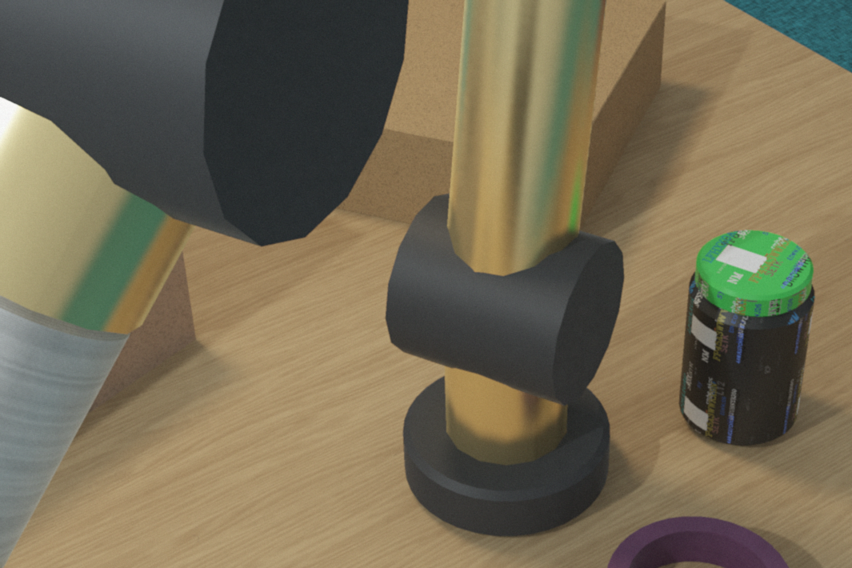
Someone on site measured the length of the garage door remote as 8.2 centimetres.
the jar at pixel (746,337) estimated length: 12.6 centimetres
